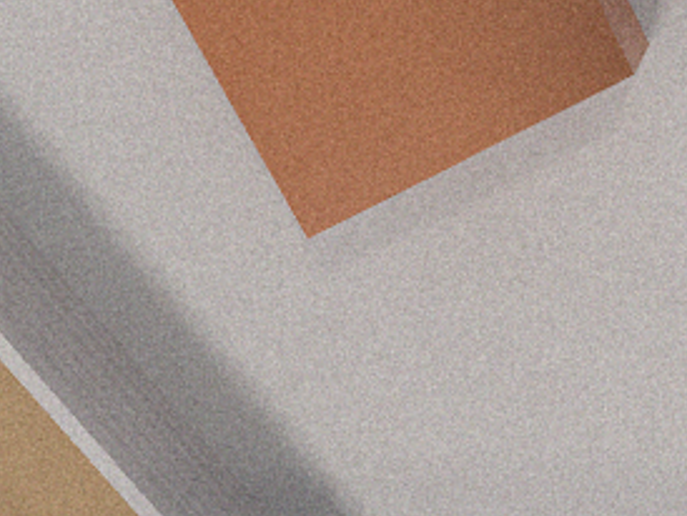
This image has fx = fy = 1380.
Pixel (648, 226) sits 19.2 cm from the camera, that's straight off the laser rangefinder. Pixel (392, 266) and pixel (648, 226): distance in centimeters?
3.8 cm.
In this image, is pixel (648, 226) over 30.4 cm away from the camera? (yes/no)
No.
